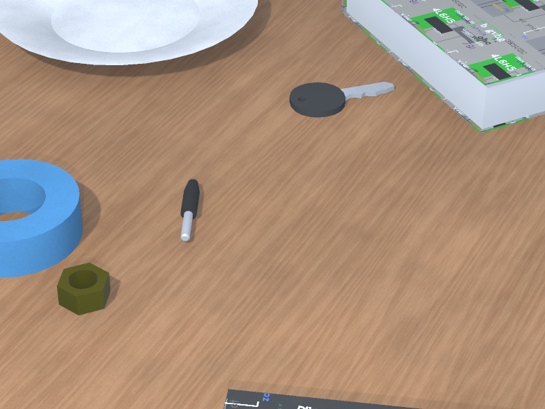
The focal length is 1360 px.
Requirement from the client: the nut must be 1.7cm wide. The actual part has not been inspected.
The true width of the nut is 2.2cm.
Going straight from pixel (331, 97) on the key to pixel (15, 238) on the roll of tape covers 19.4cm.
